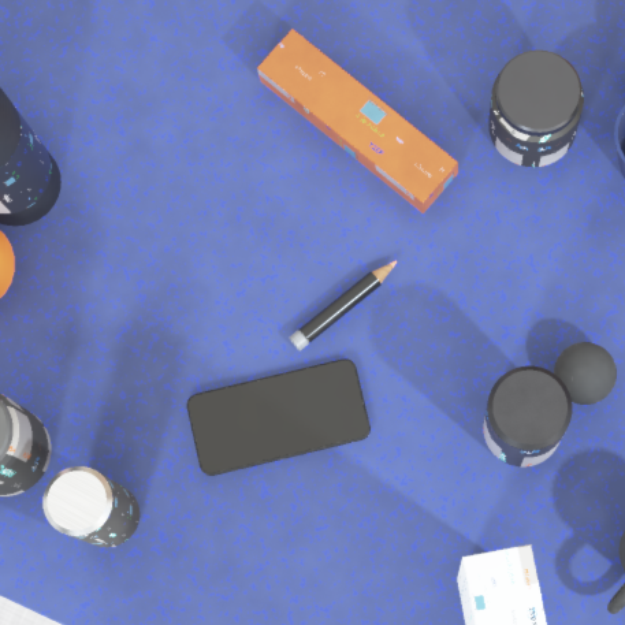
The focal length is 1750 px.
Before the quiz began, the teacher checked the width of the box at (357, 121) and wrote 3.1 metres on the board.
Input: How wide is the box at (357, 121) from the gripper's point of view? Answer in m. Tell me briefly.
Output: Roughly 0.05 metres. The 3.1 metres figure must have the wrong number or unit.
